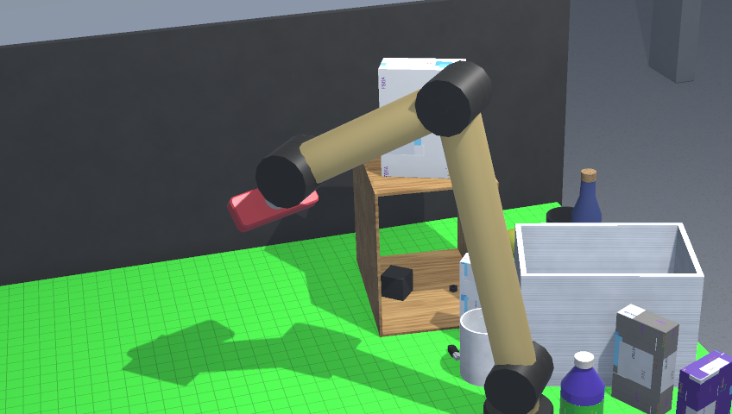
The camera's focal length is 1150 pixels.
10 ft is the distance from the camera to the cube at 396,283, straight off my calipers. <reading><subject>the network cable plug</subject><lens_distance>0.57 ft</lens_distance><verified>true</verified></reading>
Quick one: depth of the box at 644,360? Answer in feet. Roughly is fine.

8

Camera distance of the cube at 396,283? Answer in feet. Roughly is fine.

10

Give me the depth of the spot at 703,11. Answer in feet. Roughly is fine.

28

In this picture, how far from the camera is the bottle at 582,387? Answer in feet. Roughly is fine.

8

